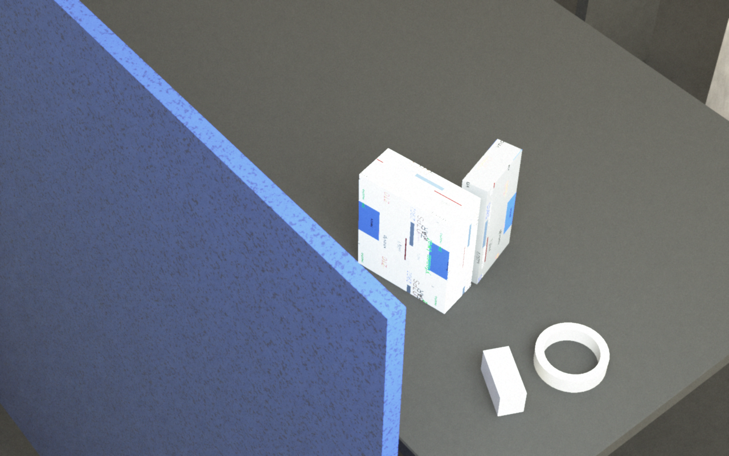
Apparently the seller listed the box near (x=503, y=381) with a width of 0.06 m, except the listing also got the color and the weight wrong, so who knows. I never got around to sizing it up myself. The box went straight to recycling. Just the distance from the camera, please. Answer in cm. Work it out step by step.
Actual span ≈ 4.6 cm
Edges: (487, 386), (519, 375)
Span in pixels = √((519 − 487)² + (386 − 375)²) = 34 px
Focal length ≈ 1310 px
Distance = focal length × actual span ÷ span in pixels = 1310 × 4.6 ÷ 34 = 177.2 cm
